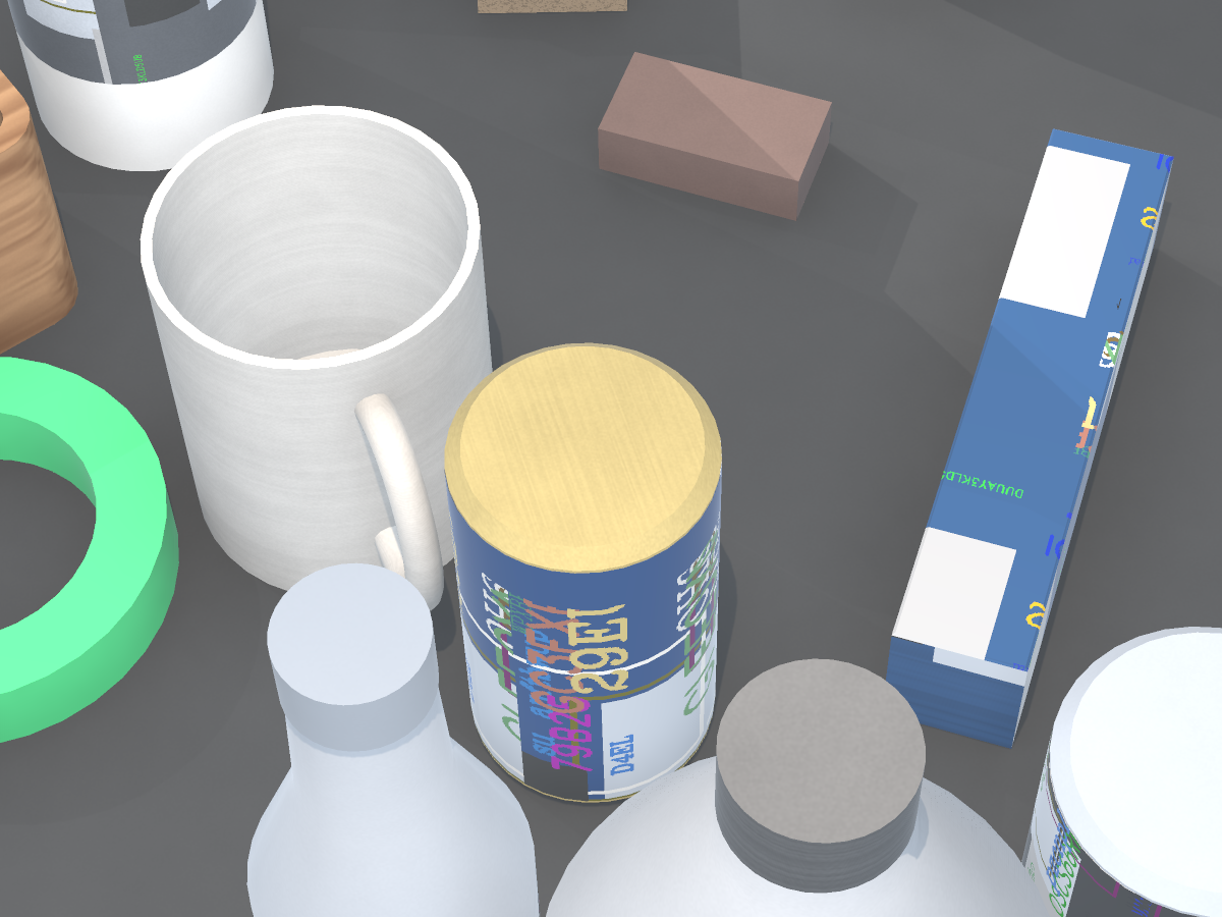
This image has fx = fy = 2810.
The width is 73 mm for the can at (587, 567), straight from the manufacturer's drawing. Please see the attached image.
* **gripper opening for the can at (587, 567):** 73 mm
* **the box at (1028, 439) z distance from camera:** 868 mm
